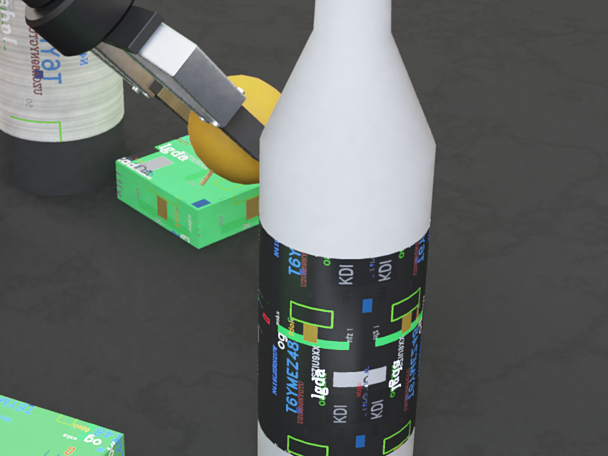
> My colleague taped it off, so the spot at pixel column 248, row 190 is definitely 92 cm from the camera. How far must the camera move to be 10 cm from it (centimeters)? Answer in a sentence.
It works out to 82 cm.
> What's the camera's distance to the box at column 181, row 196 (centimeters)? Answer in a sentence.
The camera is 90.9 cm from the box at column 181, row 196.
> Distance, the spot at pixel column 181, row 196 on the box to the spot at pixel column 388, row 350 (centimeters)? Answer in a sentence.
It comes to 30.3 cm.
